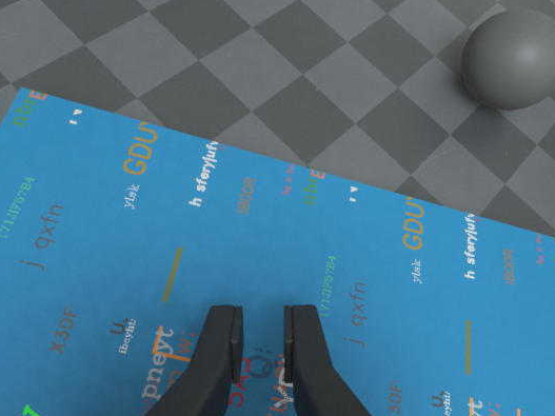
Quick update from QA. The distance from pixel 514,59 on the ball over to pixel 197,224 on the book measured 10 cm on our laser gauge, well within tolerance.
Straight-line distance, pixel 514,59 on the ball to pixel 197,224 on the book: 10 cm.
